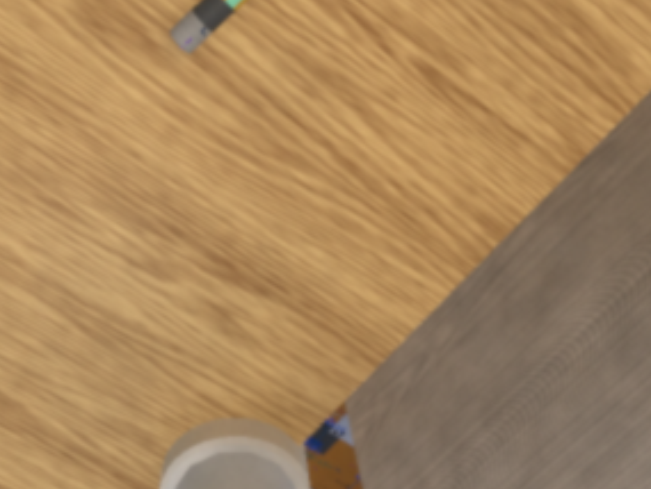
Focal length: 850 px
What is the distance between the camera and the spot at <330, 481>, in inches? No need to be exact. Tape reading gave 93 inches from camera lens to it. 93
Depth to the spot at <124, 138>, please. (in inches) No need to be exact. 23
